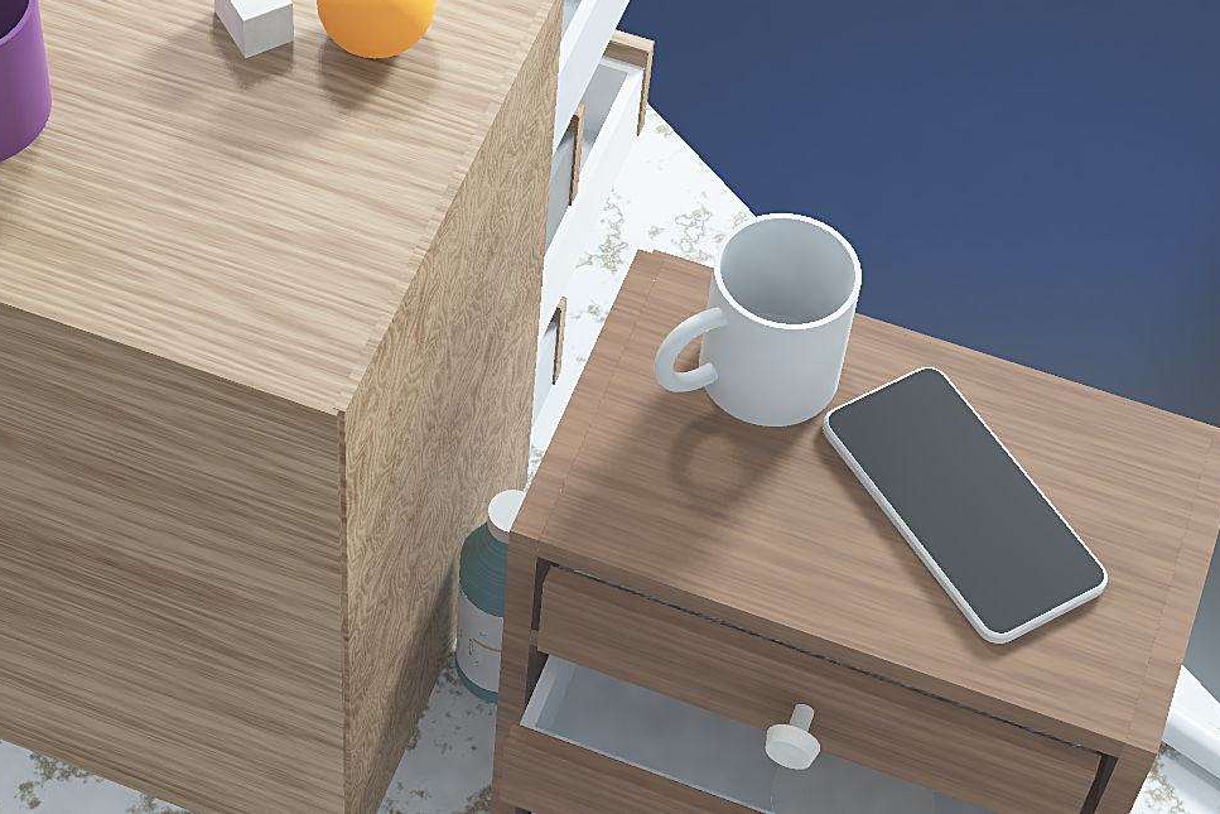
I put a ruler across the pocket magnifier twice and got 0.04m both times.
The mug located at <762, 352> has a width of 0.08m.
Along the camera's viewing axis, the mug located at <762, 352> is 1.41m out.
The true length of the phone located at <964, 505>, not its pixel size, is 0.15m.
